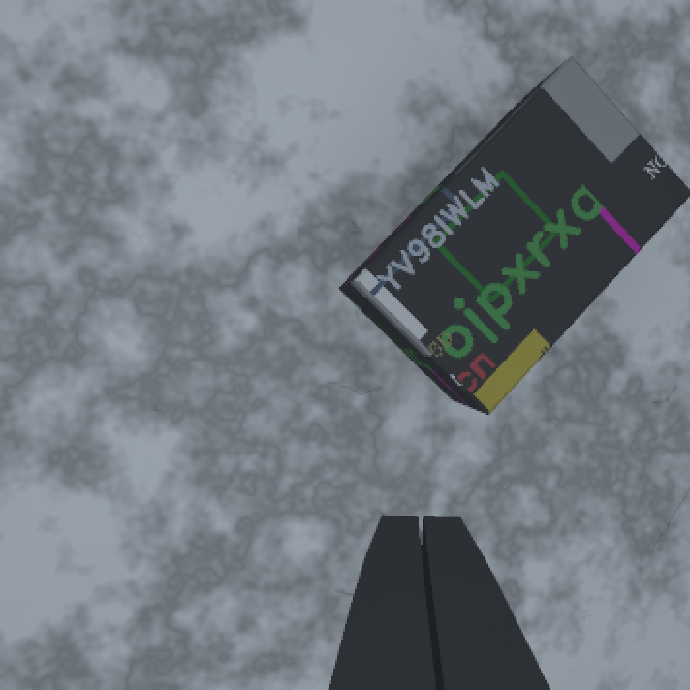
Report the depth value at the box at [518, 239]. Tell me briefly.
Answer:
The depth of the box at [518, 239] is 14 centimeters.
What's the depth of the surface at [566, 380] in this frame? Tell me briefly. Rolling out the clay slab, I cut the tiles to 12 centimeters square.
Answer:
The z-distance from the camera to the surface at [566, 380] is 18 centimeters.
